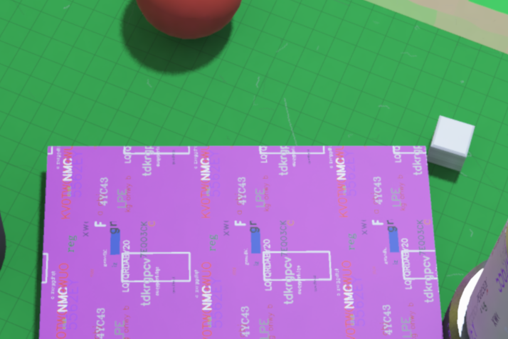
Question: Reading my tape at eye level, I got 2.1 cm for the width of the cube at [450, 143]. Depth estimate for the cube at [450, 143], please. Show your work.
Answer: Actual size = 2.1 cm (from the question)
Edge pixels: (433, 138), (468, 149)
Apparent size = sqrt((468 - 433)^2 + (149 - 138)^2) = 37 px
Focal length: about 1490 px
Distance from the camera = focal length * actual size / apparent size = 1490 * 2.1 / 37 = 84.6 cm
